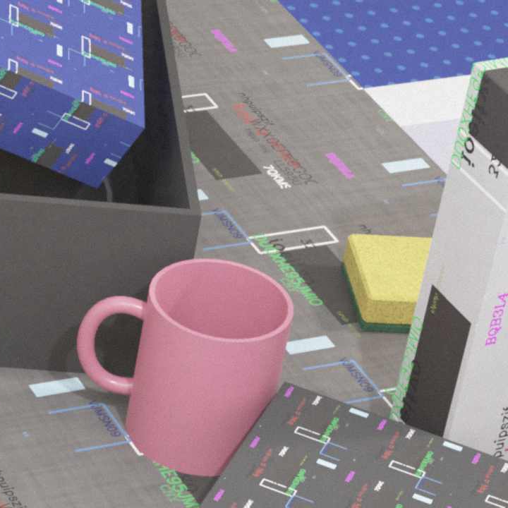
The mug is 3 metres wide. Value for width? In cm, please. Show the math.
3 metres can't be right, so I'll go by the picture.
Depth ≈ 175.0 cm
Edges: (107, 298), (266, 406)
Apparent size = sqrt((266 - 107)^2 + (406 - 298)^2) = 192 px
Focal length ≈ 3010 px
Actual size = depth * apparent size / focal length = 175.0 * 192 / 3010 = 11.2 cm
